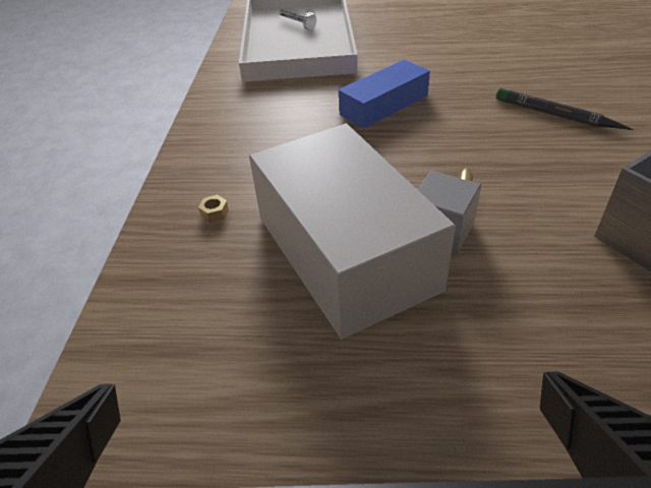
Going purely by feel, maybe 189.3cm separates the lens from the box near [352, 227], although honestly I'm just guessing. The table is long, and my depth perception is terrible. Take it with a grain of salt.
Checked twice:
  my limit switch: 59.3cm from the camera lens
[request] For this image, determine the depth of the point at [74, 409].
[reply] Around 11.4cm.
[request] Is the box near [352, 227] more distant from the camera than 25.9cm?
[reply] Yes.
